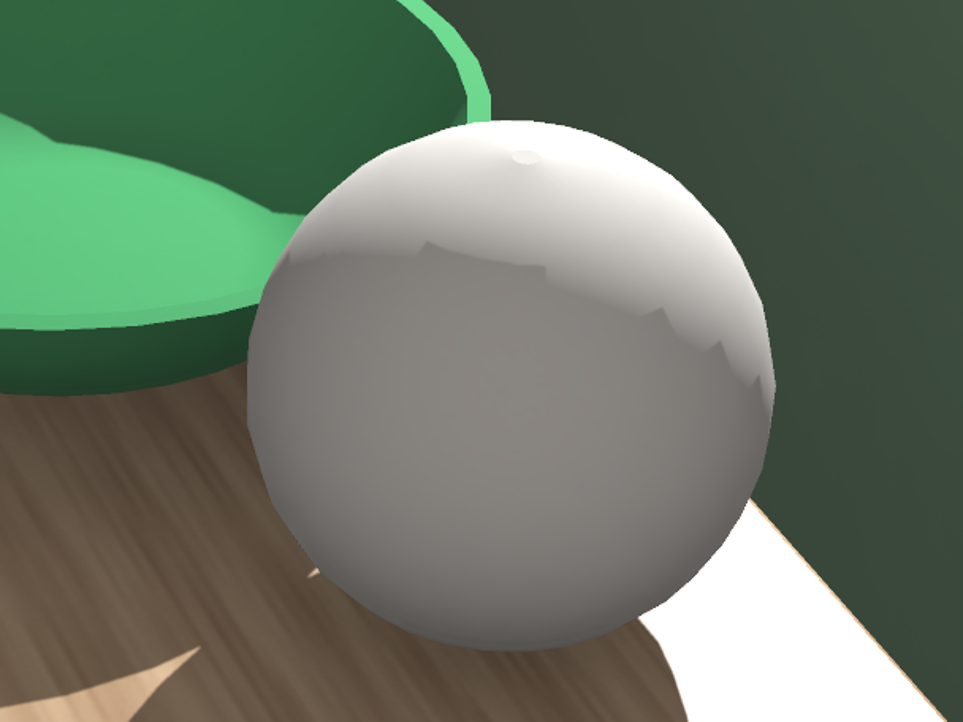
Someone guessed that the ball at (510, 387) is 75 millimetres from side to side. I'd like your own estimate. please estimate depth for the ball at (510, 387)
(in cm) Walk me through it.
Physical size: about 5.5 cm
Endpoints: (260, 470), (761, 303)
Size in pixels = sqrt((761 - 260)^2 + (470 - 303)^2) = 528 px
Focal length: about 2940 px
Depth = focal length * physical size / size in pixels = 2940 * 5.5 / 528 = 30.6 cm
